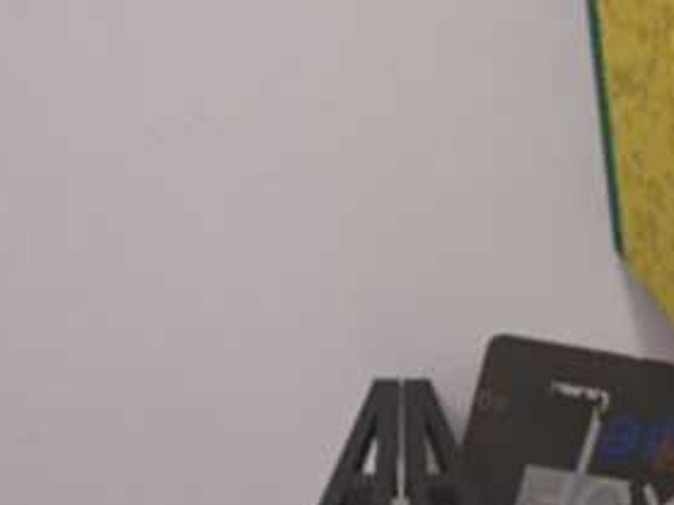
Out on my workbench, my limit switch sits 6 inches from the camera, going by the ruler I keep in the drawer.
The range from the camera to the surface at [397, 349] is 5 inches.
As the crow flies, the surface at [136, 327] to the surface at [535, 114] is 3 inches.
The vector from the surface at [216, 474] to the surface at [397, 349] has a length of 2 inches.
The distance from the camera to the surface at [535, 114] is 4 inches.
